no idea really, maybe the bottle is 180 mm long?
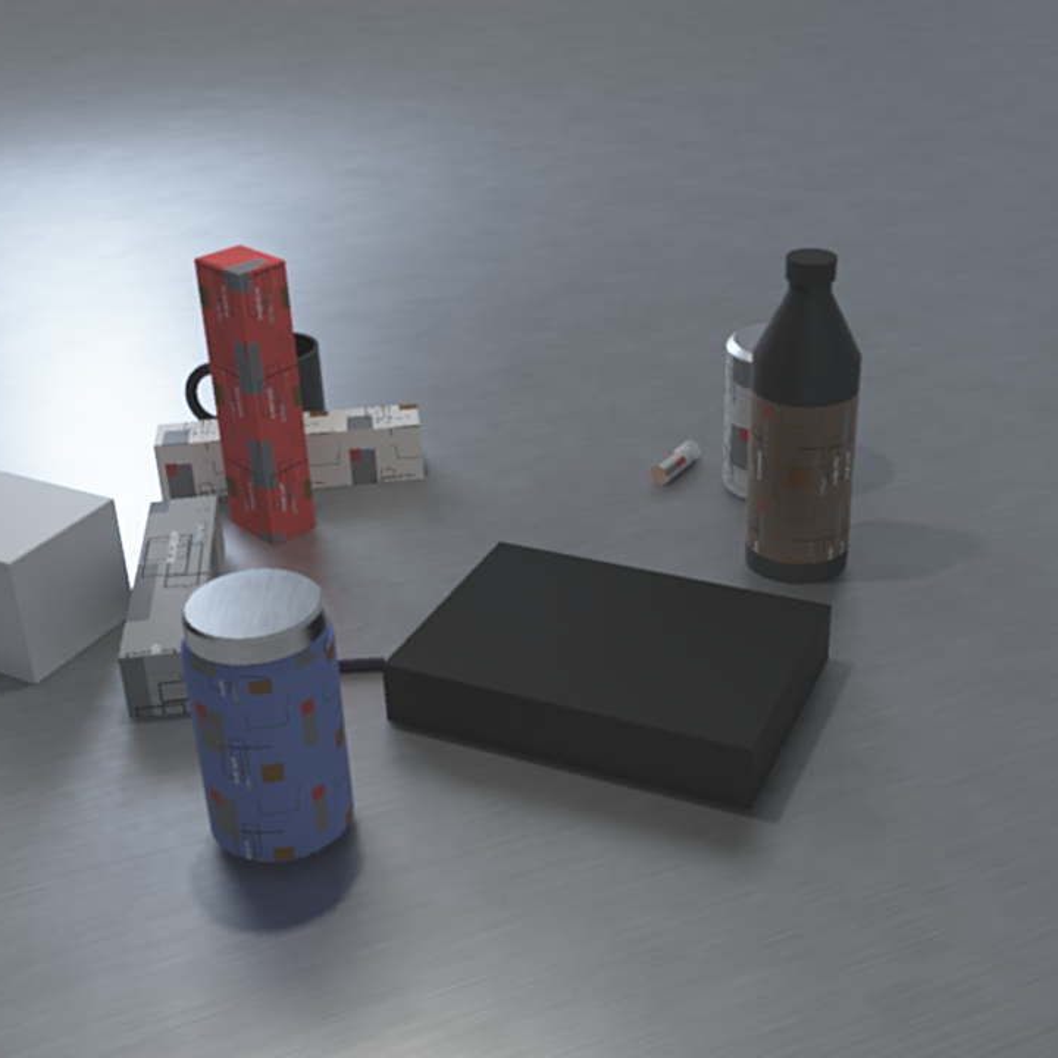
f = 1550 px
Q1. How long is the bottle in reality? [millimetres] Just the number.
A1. 210

